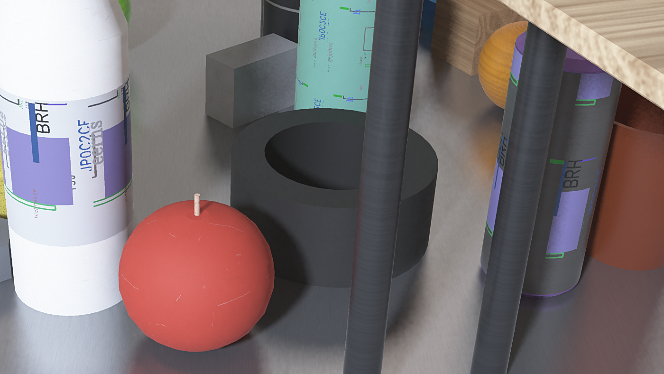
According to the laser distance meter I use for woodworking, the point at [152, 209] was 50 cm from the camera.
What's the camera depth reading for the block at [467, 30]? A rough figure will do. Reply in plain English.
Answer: 65 cm.
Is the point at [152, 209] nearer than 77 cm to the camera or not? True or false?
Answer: true
